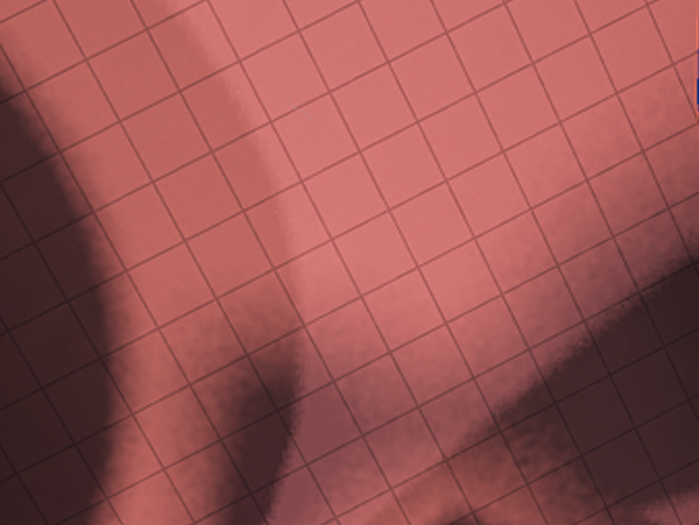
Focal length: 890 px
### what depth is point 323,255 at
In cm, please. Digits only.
16.9

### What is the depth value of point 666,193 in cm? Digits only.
17.1

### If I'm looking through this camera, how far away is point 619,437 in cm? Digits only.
17.4

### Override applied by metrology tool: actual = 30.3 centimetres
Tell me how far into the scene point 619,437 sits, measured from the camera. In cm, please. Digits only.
30.3

